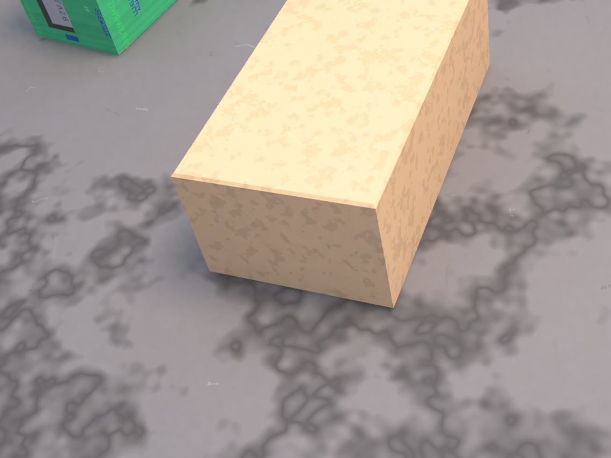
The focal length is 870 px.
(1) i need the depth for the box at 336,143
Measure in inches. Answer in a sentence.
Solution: The depth is 9.1 inches.
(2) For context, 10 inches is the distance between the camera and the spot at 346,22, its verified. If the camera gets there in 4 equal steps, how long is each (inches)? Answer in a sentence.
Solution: It works out to 2.5 inches.
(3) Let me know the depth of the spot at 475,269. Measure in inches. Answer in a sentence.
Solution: The depth is 9.2 inches.
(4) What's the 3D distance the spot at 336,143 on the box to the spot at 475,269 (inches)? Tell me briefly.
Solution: Straight line: 2.1 inches.
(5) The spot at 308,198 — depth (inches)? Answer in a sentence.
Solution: The depth is 8.2 inches.
